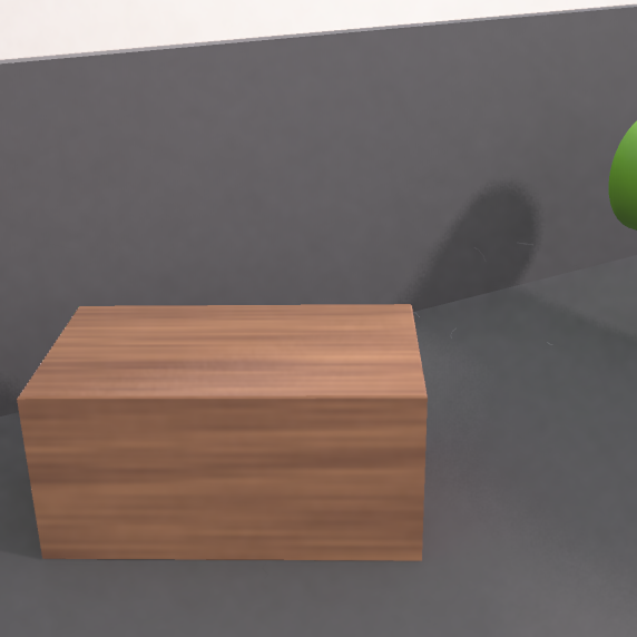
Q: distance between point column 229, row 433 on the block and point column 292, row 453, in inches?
Approx. 0.4 inches.

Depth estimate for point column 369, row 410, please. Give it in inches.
Approx. 5.7 inches.

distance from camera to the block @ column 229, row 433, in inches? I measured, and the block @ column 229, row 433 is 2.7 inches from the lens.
2.7 inches.

